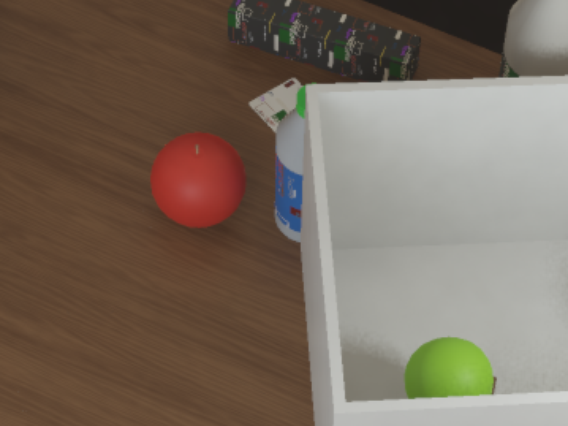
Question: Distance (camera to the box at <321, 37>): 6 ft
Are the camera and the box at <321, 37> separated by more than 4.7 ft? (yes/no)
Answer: yes

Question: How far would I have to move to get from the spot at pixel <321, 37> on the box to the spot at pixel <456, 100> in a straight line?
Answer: 0.9 ft

